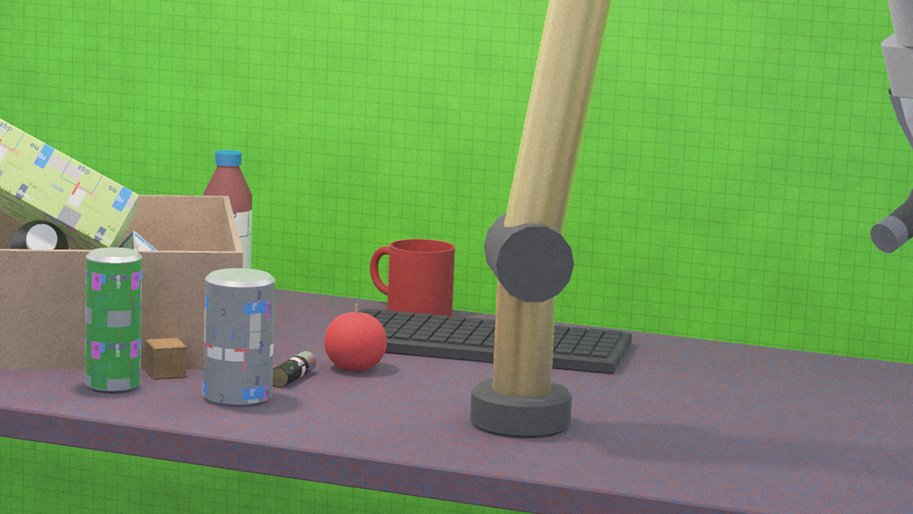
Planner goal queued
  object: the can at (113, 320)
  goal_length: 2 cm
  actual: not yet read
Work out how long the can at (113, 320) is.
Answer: Approximately 14 cm
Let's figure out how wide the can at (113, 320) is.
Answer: Approximately 5 cm
